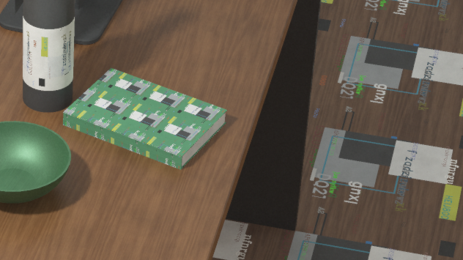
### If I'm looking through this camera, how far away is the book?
3.07 metres

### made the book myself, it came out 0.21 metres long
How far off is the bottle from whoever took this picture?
3.09 metres

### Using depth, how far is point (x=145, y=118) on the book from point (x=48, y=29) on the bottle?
0.2 metres

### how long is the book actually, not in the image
0.21 metres

